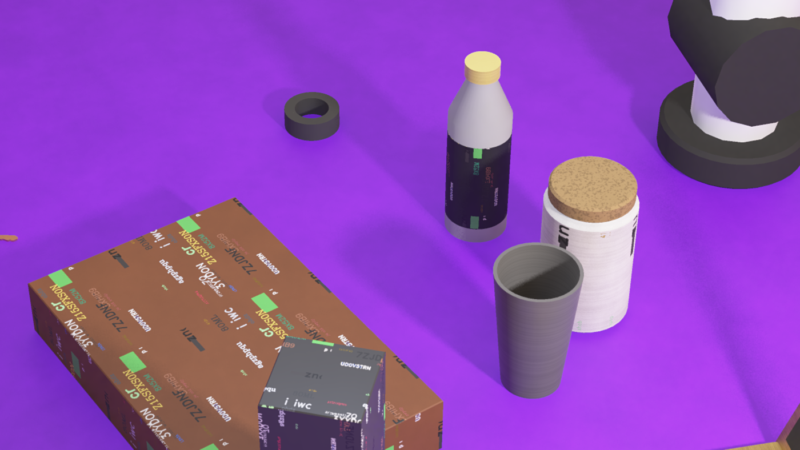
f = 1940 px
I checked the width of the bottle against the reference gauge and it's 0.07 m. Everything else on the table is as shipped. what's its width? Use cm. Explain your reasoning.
Real size ≈ 7.0 cm (given)
So the width is 7.0 cm.
